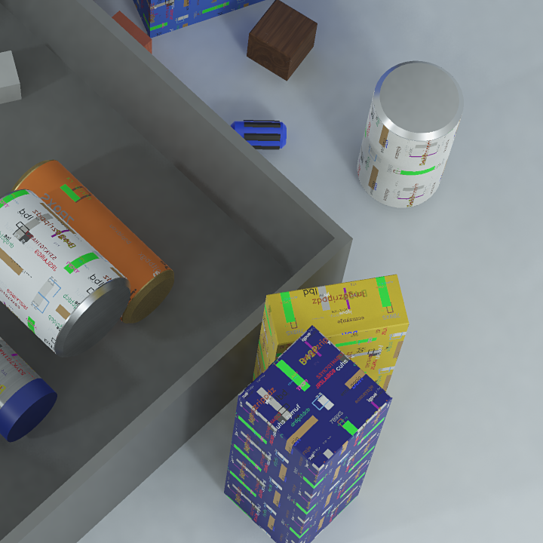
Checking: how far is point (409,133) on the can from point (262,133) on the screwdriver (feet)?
0.5 feet
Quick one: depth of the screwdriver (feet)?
5.1 feet
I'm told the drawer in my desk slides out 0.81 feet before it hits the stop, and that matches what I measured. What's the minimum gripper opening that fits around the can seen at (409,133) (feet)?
0.2 feet
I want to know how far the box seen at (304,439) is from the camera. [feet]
4.2 feet
